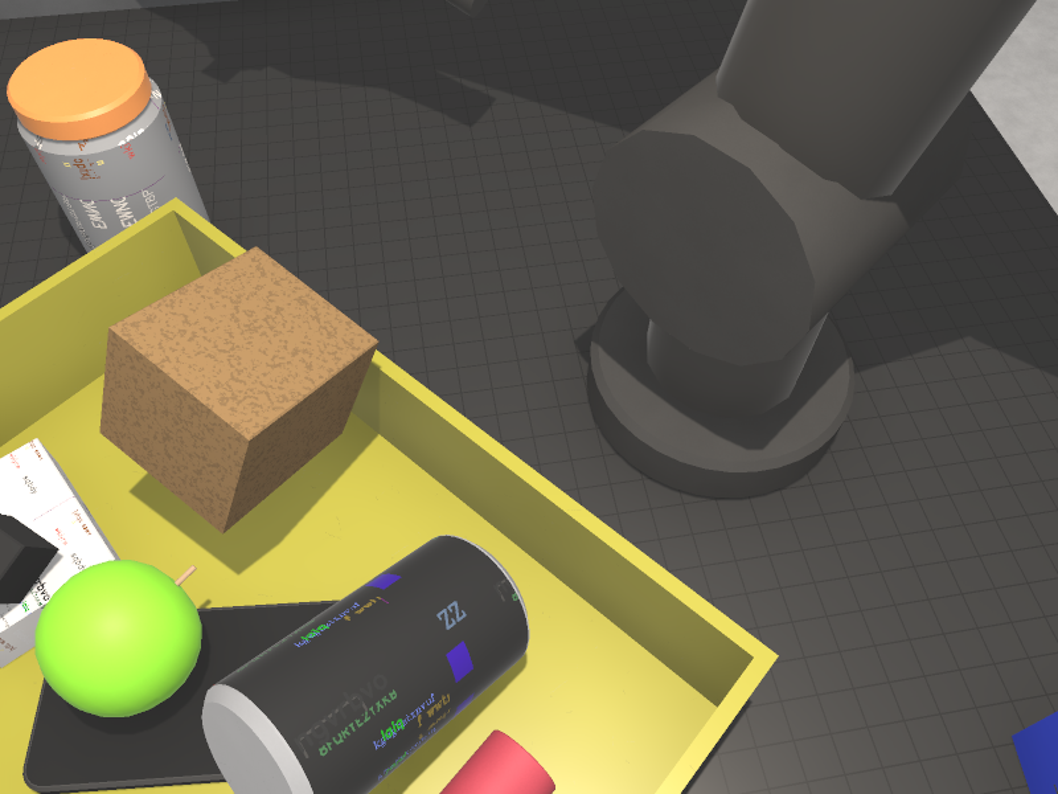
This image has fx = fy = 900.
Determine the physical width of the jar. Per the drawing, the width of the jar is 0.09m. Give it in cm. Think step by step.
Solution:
True size = 9.0 cm (from the question)
There's nothing to calculate: the width is 9.0 cm.
